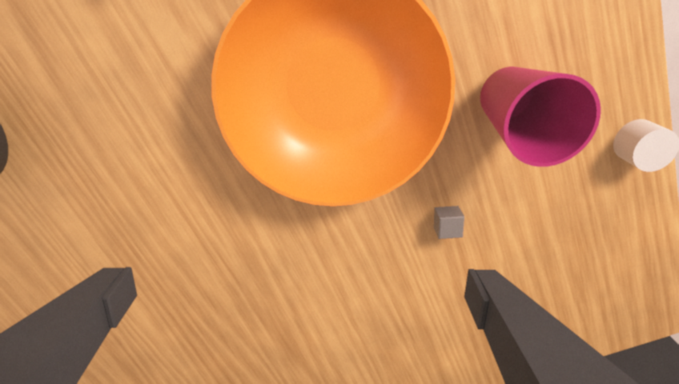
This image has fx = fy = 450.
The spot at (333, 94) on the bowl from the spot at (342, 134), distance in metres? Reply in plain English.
~0.037 metres

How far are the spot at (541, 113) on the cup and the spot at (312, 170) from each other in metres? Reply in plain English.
About 0.204 metres apart.

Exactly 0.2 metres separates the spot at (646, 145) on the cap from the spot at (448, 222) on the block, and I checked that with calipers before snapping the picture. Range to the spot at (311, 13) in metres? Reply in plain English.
0.386 metres.

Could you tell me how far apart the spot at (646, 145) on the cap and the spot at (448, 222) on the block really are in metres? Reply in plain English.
It comes to 0.2 metres.

